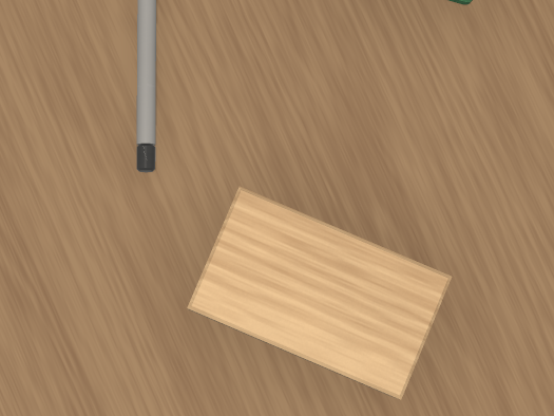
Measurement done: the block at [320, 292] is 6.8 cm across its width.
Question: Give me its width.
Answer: 6.8 cm

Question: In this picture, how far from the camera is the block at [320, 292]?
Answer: 58.3 cm

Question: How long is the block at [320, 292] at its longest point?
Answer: 11.7 cm

